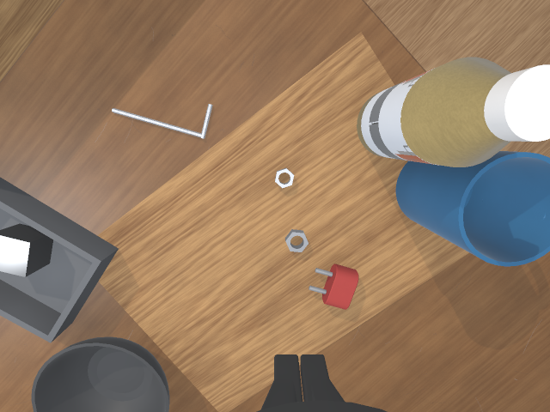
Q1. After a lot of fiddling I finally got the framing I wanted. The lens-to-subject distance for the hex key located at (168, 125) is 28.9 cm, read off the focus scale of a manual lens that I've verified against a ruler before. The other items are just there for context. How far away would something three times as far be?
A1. 86.7 cm

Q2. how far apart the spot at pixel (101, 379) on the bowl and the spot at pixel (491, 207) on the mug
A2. 40.3 cm

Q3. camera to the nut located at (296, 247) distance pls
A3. 30.8 cm

